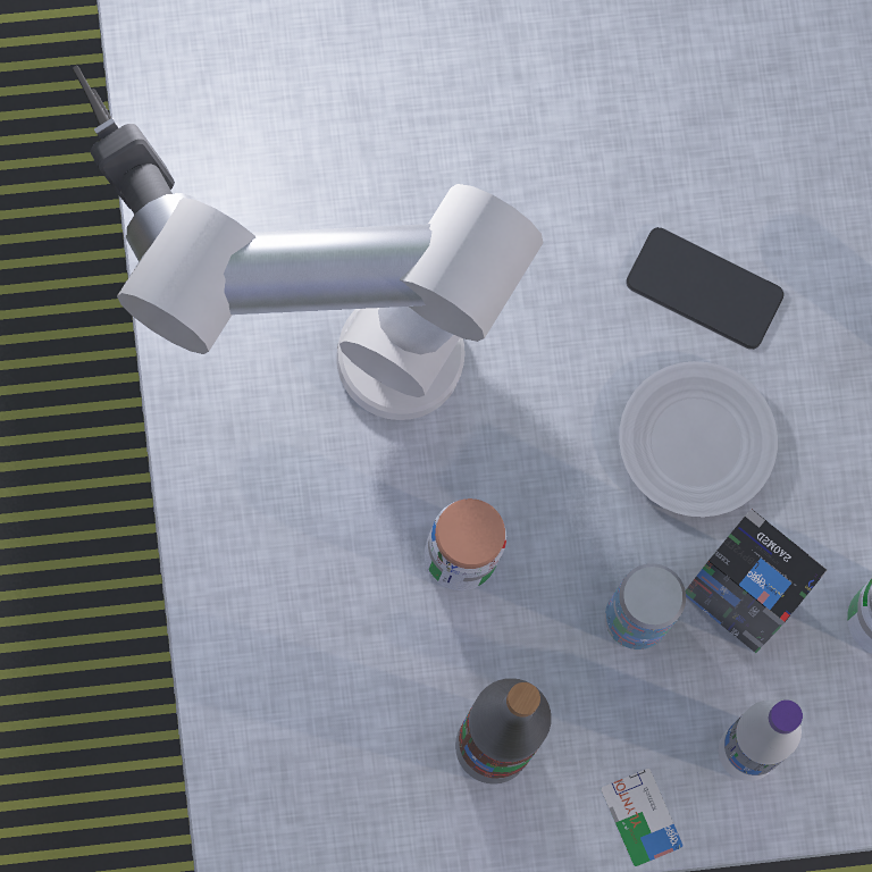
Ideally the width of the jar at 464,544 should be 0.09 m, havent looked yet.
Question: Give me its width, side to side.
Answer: 0.07 m

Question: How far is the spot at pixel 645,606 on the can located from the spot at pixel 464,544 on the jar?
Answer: 0.19 m

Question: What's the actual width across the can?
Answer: 0.06 m

